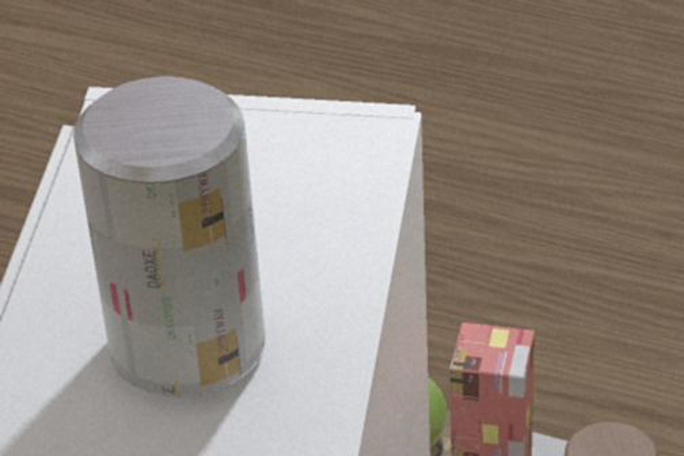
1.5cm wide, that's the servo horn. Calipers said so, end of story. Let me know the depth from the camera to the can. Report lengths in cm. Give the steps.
Physical span: about 6.4 cm
Opposite edges: (93, 249), (254, 223)
Span in the image = sqrt((254 - 93)^2 + (249 - 223)^2) = 163 px
Focal length: about 2100 px
Distance = focal length * physical span / span in the image = 2100 * 6.4 / 163 = 82.5 cm
